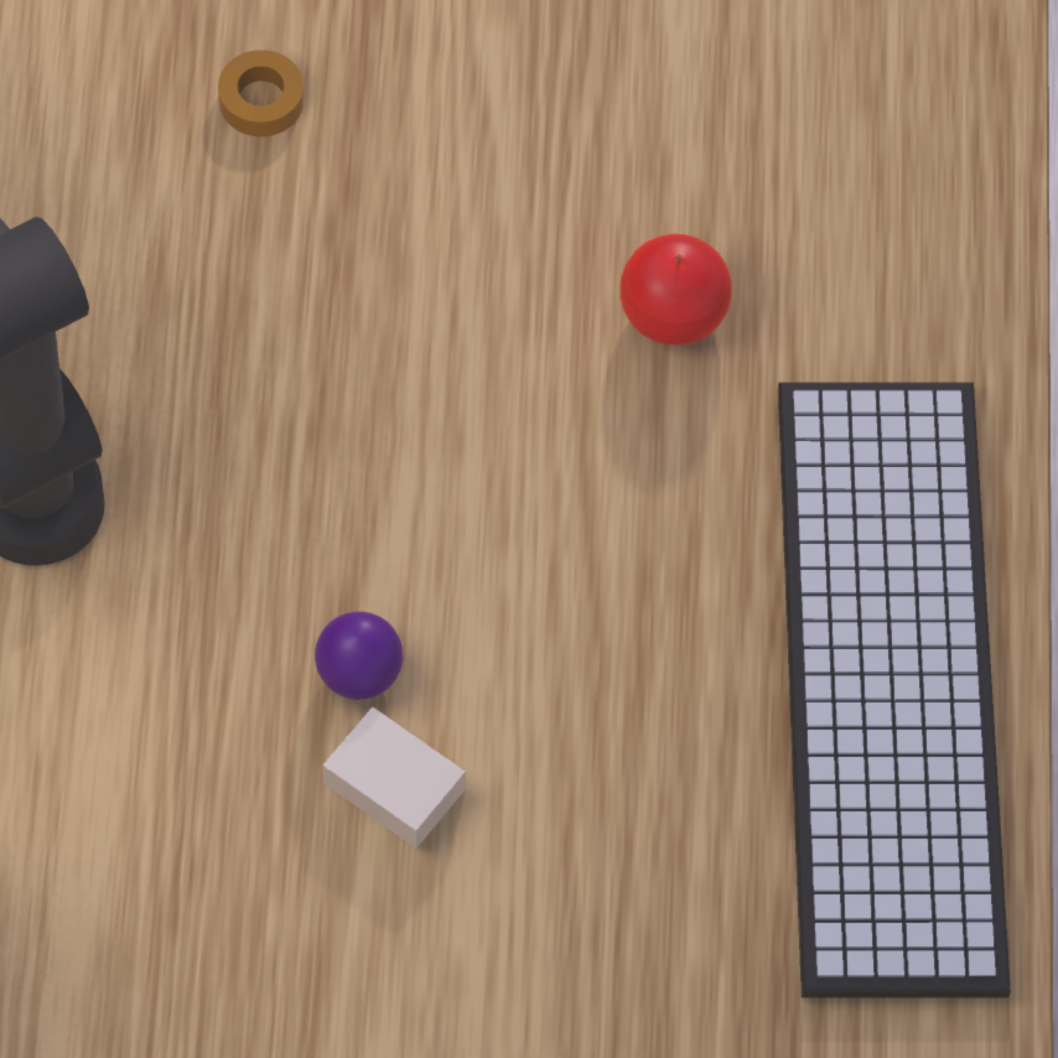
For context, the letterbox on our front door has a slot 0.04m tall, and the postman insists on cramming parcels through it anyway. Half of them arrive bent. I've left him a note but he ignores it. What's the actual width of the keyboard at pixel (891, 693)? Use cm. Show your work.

Depth: about 302.7 cm
Opposite edges: (789, 693), (991, 685)
Size in the image = sqrt((991 - 789)^2 + (693 - 685)^2) = 202 px
Focal length: about 4710 px
Physical size = depth * size in the image / focal length = 302.7 * 202 / 4710 = 13.0 cm
